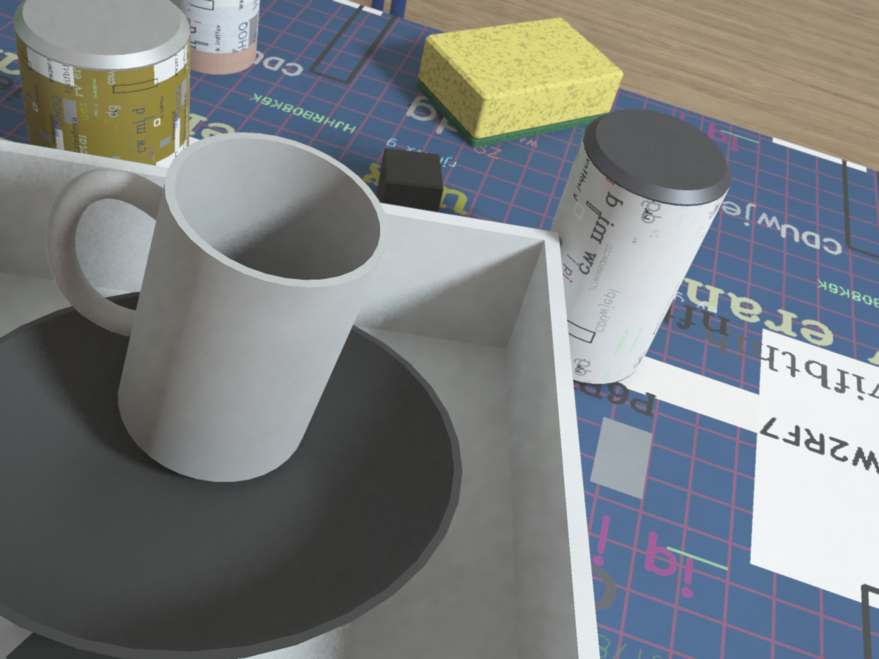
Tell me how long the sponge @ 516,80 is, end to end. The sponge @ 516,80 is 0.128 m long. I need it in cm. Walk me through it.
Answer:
Actual size ≈ 12.8 cm (given)
There's nothing to calculate: the length is 12.8 cm.
